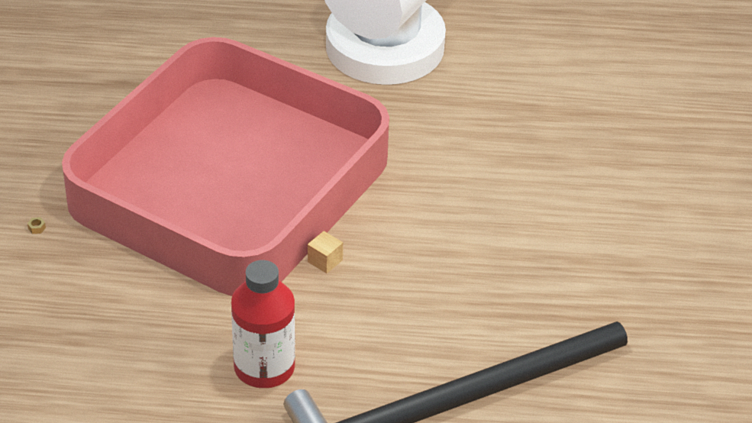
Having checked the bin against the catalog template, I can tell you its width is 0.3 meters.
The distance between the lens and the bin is 2.1 meters.
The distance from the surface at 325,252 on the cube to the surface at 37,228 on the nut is 0.3 meters.
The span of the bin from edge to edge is 0.3 meters.
